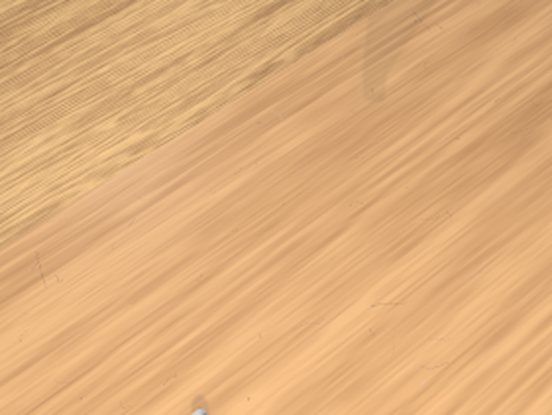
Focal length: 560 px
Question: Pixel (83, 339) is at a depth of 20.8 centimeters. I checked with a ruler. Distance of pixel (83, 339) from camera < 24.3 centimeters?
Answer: yes

